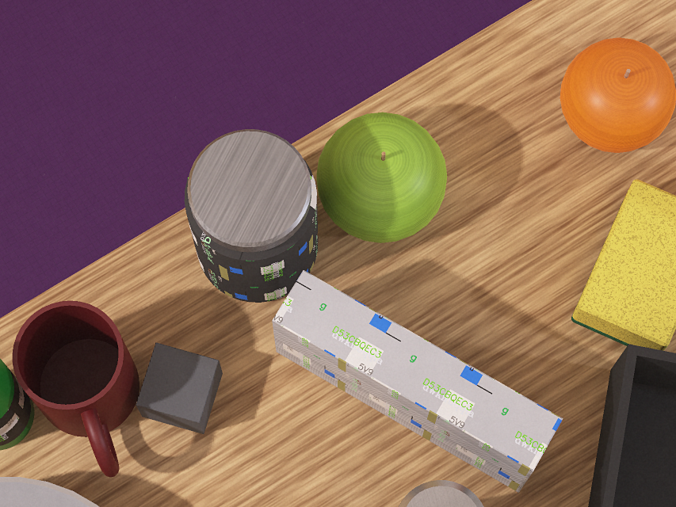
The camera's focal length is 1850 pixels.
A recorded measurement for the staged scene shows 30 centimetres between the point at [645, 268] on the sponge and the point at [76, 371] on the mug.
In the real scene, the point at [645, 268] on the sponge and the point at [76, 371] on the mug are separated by 30 centimetres, point to point.
